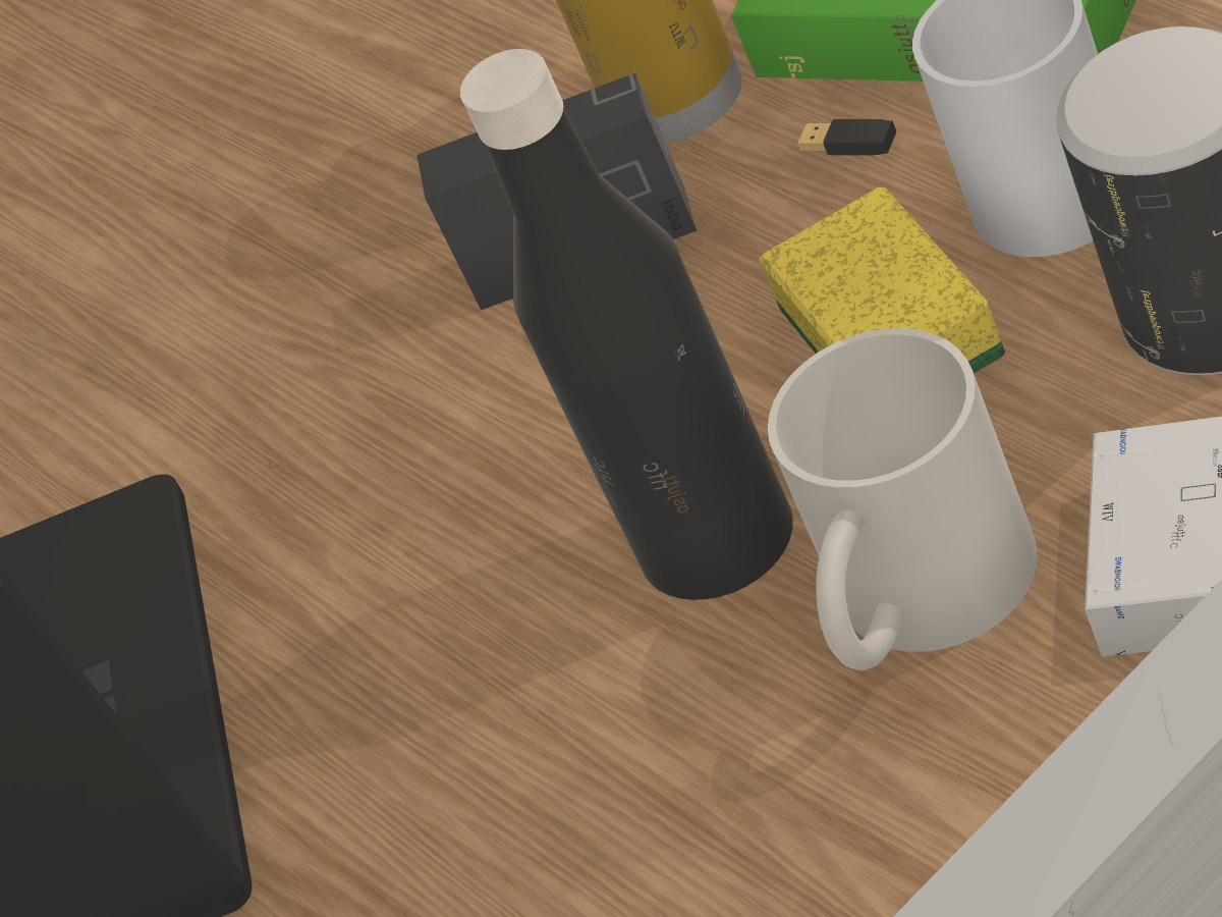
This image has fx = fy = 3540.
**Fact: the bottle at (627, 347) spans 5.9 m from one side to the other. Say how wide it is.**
About 5.9 cm, going by the photo. Is 5.9 m a typo?

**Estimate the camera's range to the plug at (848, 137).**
Roughly 143 cm

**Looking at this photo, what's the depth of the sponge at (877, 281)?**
Roughly 133.3 cm

